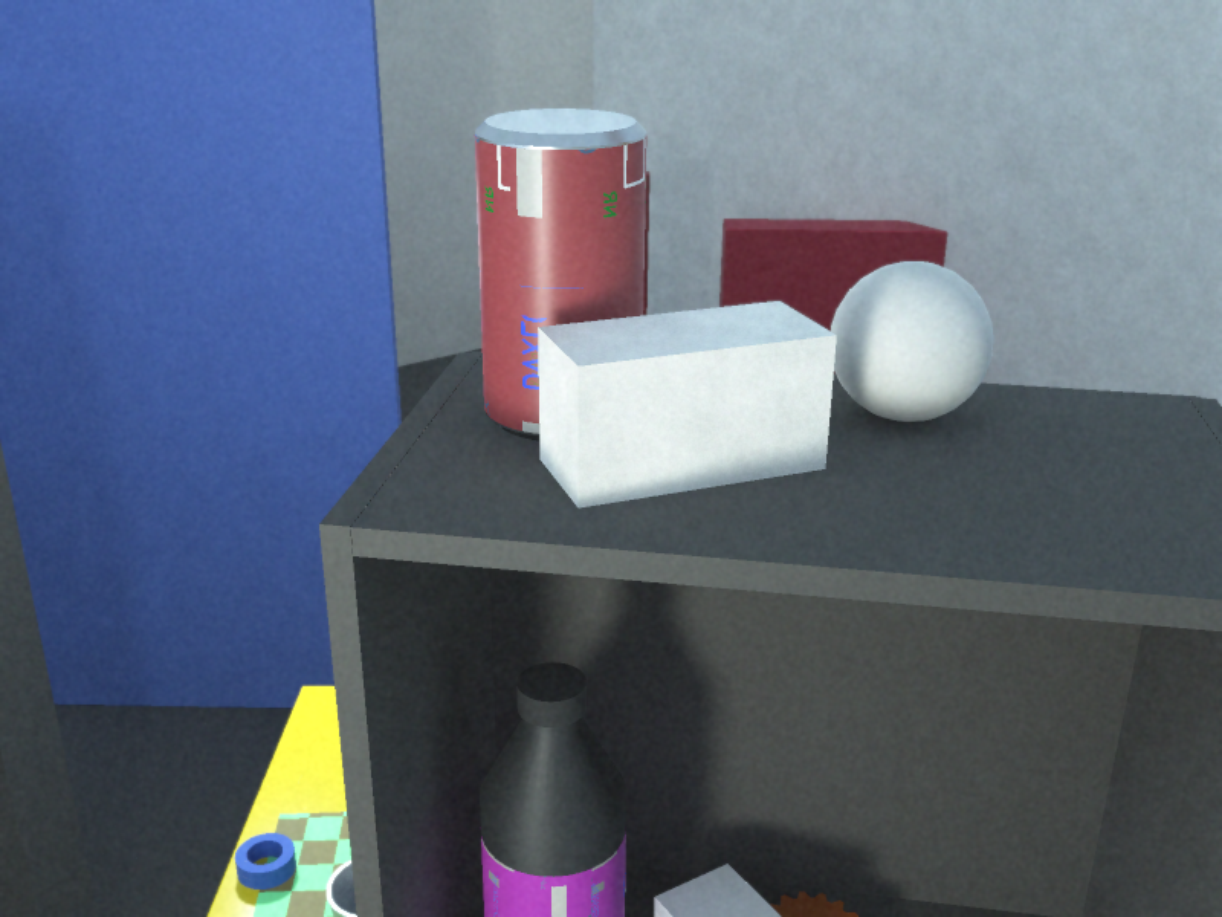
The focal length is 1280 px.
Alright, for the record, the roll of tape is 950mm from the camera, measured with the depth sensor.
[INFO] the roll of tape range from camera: 950mm
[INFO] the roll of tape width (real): 45mm
